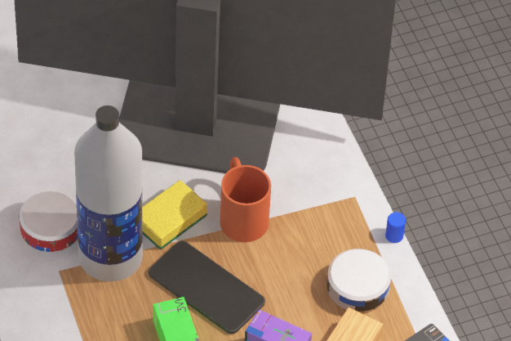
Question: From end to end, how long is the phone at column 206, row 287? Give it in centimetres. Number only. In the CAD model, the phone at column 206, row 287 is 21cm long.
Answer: 21

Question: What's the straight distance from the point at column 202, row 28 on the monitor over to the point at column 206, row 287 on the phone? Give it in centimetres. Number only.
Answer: 48

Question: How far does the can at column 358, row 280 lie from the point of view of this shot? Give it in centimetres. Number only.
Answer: 465

